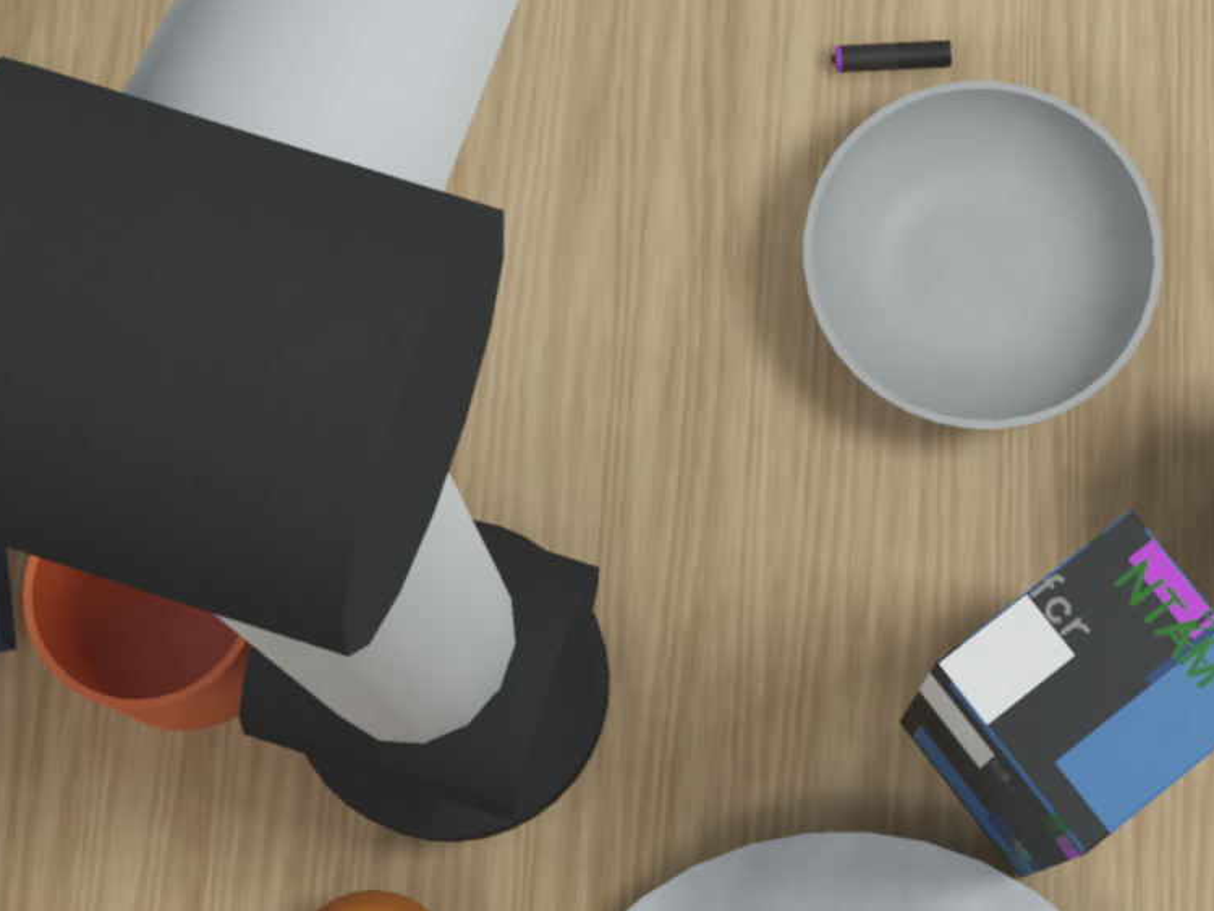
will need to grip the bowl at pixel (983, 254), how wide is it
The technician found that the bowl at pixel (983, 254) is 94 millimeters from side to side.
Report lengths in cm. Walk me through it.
Physical size = 9.4 cm (as stated)
No estimate is needed, so the answer is 9.4 cm.
